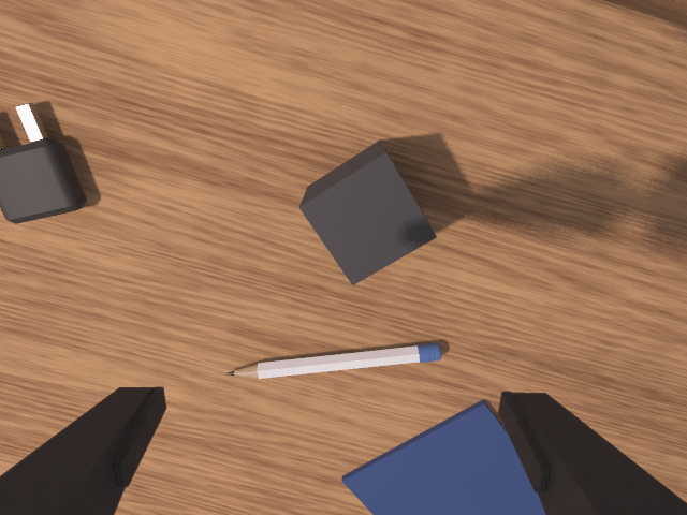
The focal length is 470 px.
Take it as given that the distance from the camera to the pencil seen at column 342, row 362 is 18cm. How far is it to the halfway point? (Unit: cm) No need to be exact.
9
